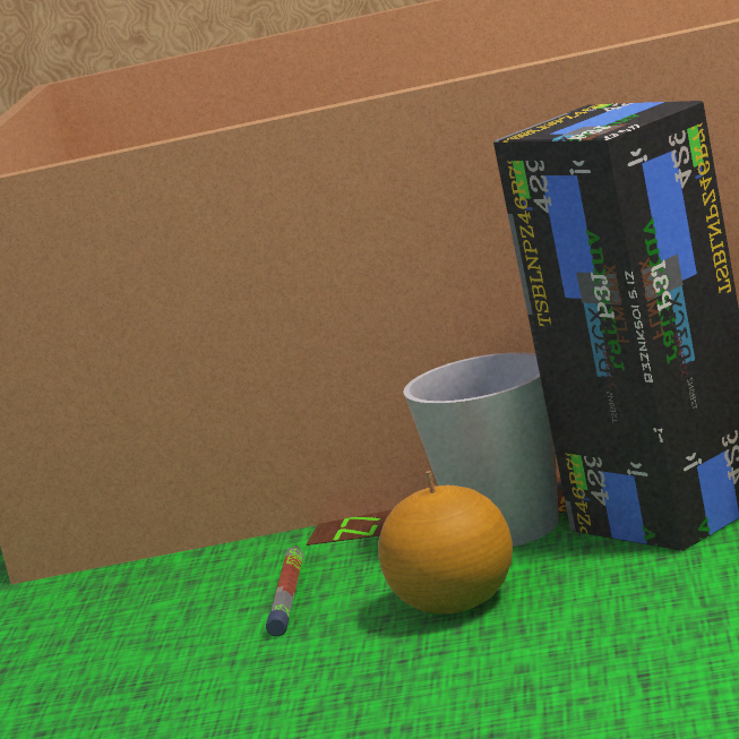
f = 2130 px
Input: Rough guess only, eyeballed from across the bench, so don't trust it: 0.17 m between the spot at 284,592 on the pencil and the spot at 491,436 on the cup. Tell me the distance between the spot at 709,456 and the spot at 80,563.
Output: In the real scene, the spot at 709,456 and the spot at 80,563 are separated by 0.36 m, point to point.
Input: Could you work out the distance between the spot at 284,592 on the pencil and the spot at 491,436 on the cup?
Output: A string stretched from the spot at 284,592 on the pencil to the spot at 491,436 on the cup would measure 0.13 m.
